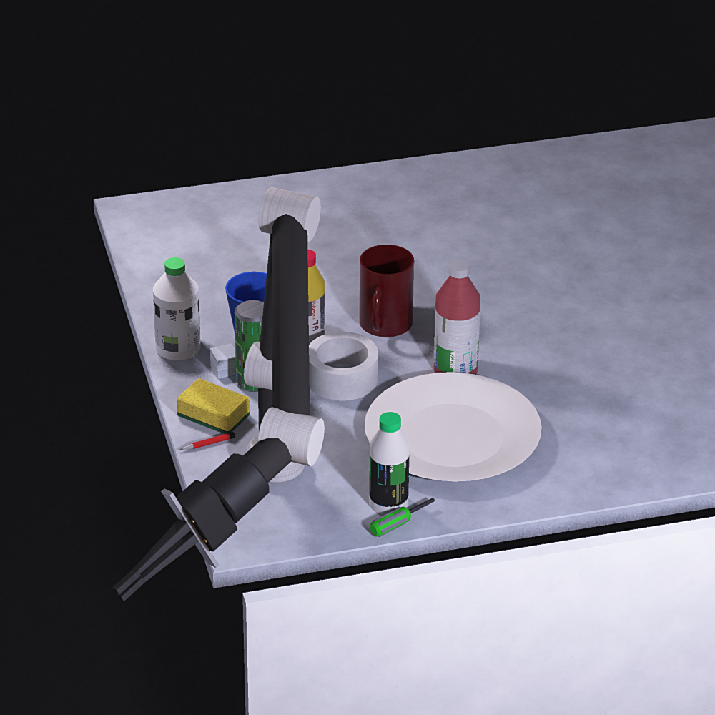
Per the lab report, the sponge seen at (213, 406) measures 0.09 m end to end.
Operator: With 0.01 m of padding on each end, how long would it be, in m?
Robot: 0.11 m
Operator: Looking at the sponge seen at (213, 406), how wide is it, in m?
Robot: 0.06 m
